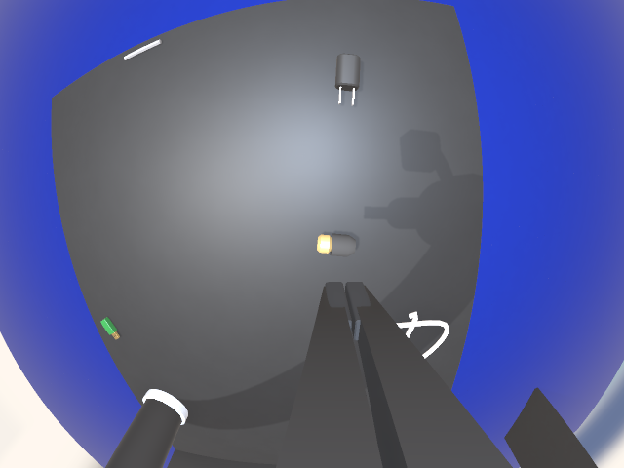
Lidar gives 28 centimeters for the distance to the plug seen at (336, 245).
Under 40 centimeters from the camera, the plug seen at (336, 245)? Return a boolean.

true

